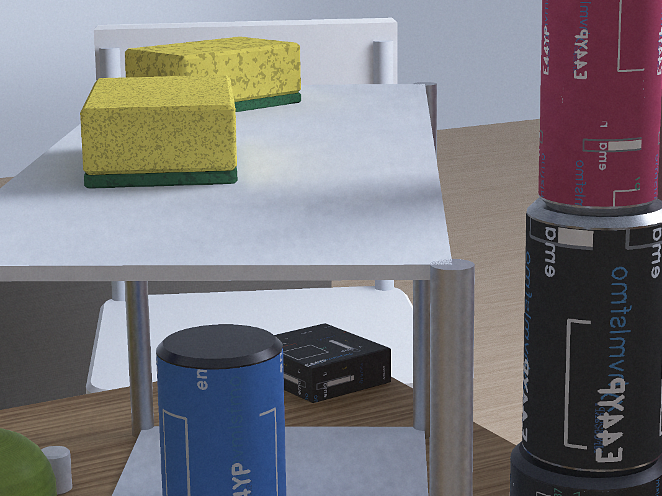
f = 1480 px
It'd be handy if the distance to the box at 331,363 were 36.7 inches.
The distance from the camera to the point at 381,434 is 40.1 inches.
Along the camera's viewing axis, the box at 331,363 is 43.3 inches out.
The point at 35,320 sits 97.8 inches from the camera.
